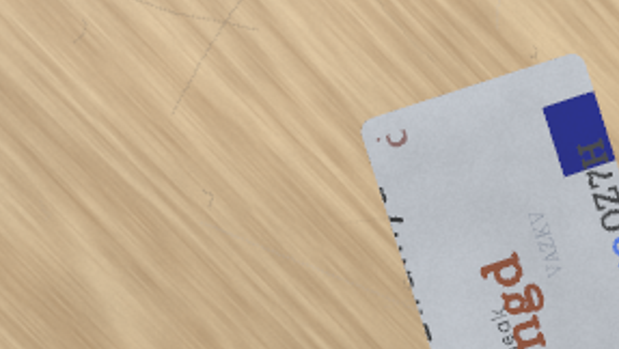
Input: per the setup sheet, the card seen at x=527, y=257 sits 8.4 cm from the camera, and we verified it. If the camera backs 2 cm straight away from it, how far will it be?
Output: 10.4 cm
